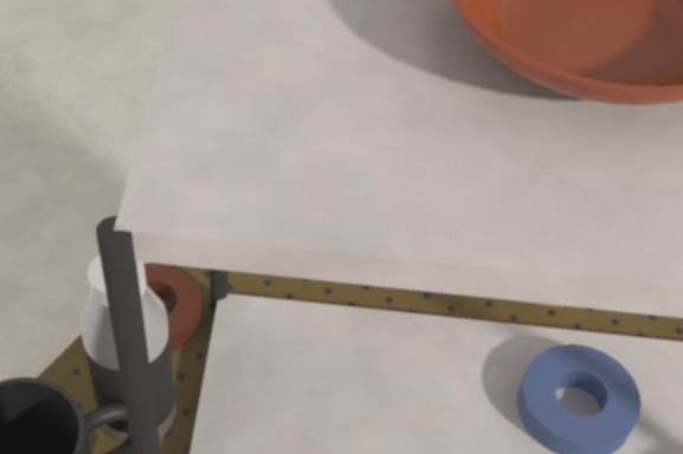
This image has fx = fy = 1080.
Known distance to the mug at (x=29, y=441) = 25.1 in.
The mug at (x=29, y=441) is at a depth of 25.1 in.
